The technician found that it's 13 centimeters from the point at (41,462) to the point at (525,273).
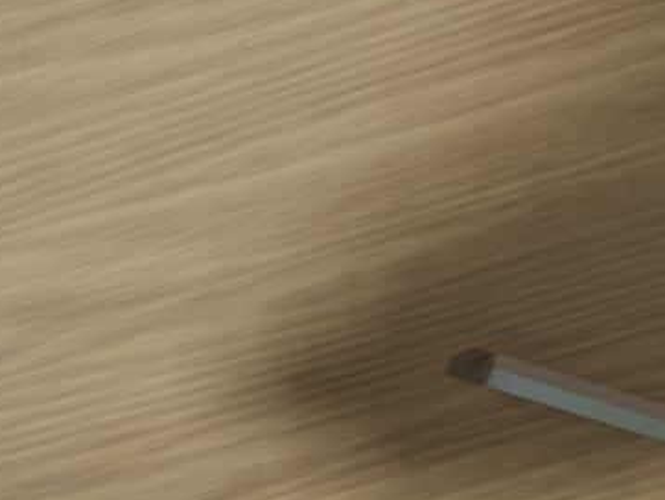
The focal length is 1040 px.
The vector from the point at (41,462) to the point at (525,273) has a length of 13 centimeters.
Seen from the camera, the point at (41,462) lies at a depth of 26.3 centimeters.
